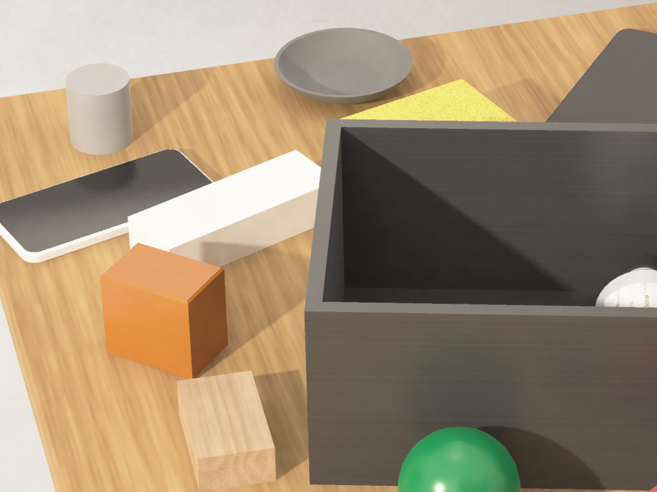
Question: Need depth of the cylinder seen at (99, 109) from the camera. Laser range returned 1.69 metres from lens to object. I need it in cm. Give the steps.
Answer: Distance from the camera = 169.0 cm (as stated)
Answer: 169.0 cm
